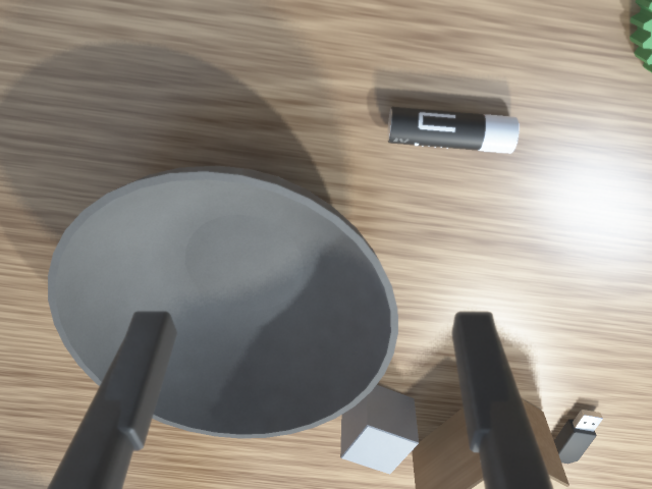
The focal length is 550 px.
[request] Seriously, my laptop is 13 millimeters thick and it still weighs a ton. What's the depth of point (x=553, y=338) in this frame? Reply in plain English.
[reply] The depth of point (x=553, y=338) is 284 millimeters.
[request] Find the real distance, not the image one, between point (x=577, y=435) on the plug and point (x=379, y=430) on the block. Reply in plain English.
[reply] A string stretched from point (x=577, y=435) on the plug to point (x=379, y=430) on the block would measure 121 millimeters.
